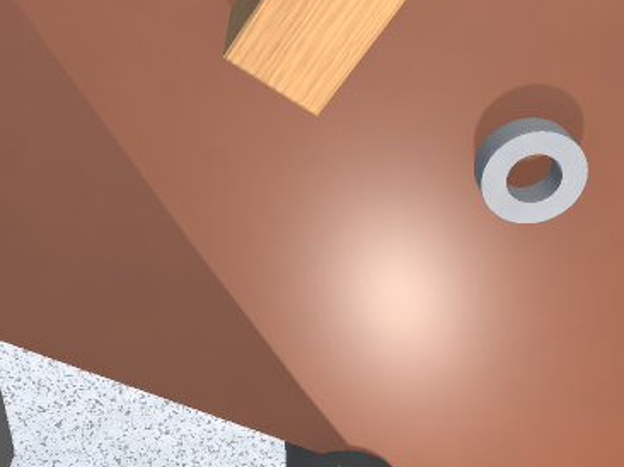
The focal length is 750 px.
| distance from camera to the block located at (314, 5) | 32 cm |
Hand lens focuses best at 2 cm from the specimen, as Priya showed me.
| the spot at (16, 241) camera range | 47 cm |
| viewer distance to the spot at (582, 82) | 43 cm |
